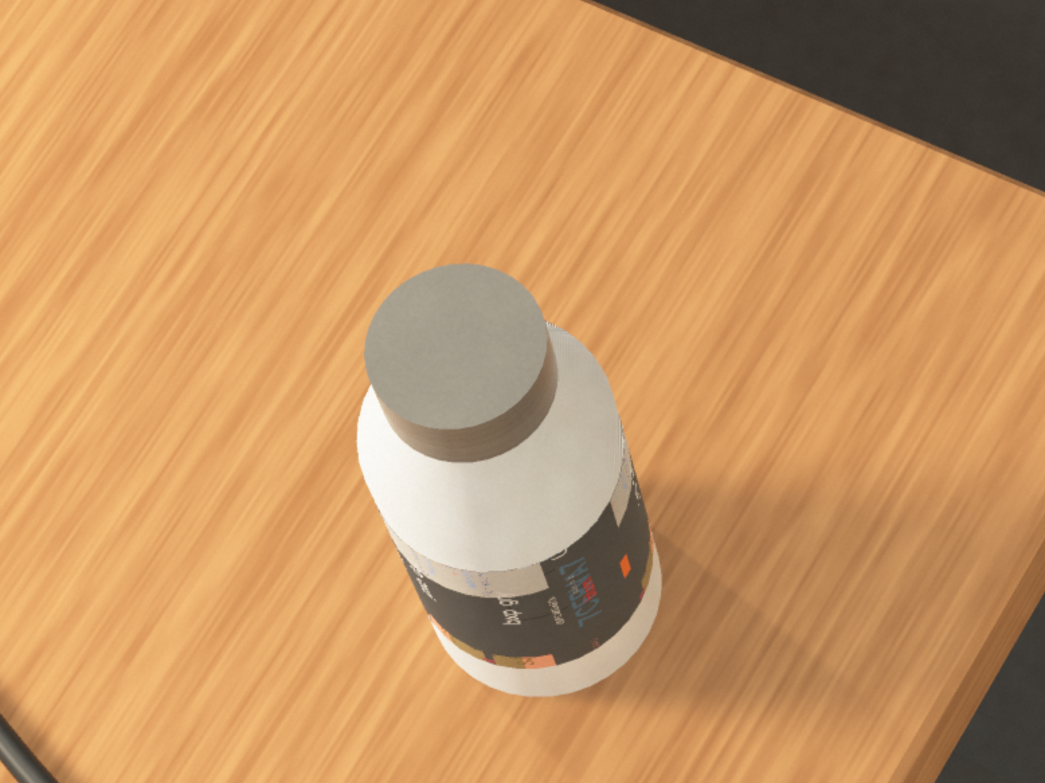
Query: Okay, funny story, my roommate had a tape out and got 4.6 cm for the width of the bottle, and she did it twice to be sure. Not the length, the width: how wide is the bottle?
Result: 4.6 cm
